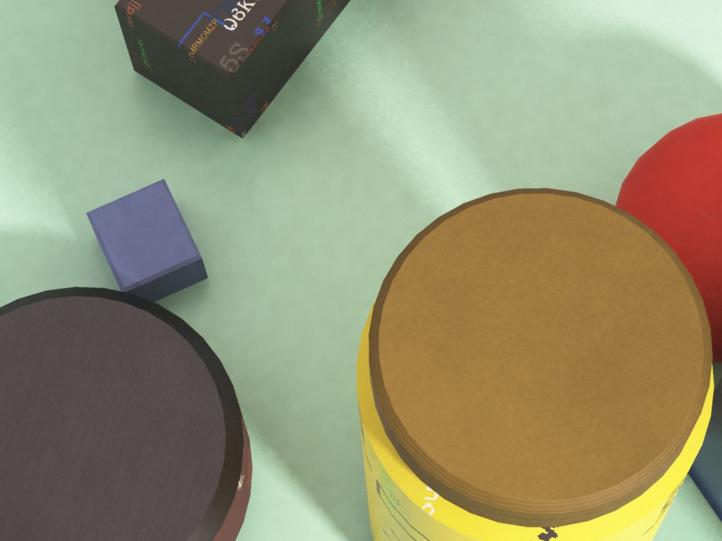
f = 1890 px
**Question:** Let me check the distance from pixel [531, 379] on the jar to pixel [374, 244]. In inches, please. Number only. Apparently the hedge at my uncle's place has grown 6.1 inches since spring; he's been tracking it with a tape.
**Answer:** 6.7

